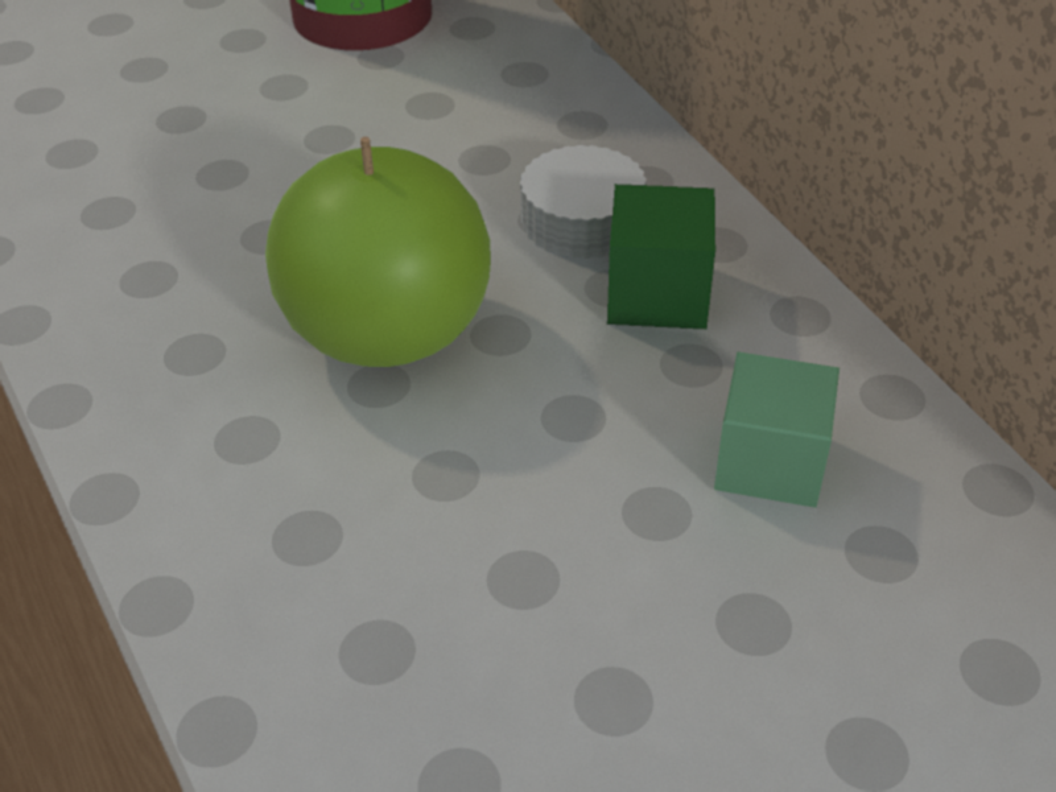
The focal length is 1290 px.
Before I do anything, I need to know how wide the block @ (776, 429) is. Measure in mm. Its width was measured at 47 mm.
47
